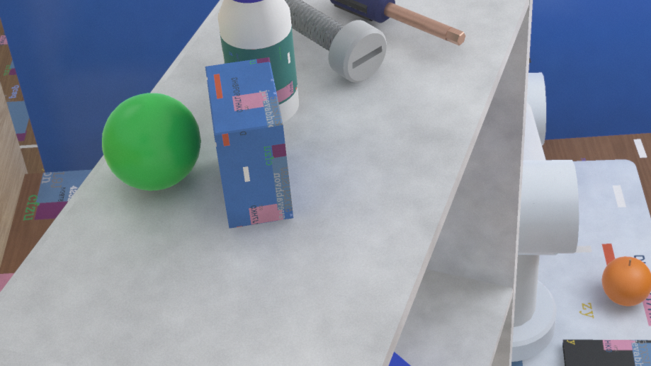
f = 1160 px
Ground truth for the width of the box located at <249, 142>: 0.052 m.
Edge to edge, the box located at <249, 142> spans 0.052 m.
